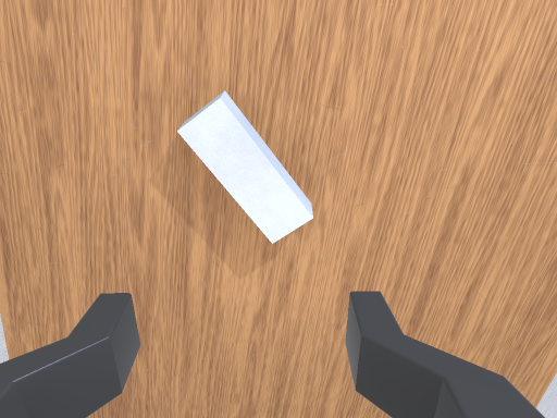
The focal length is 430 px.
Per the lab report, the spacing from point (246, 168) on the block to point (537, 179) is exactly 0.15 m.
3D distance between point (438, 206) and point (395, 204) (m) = 0.02
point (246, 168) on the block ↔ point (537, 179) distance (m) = 0.15
